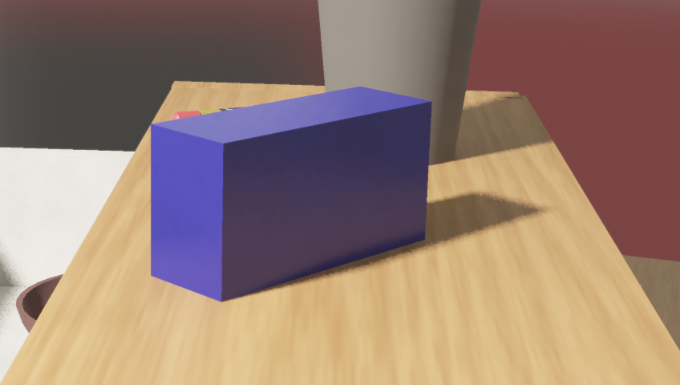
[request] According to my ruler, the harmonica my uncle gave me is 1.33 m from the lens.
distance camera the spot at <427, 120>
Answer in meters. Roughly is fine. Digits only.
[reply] 0.52
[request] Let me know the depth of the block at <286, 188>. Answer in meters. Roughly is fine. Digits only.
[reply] 0.47
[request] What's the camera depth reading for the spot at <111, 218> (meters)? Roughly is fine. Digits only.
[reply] 0.55
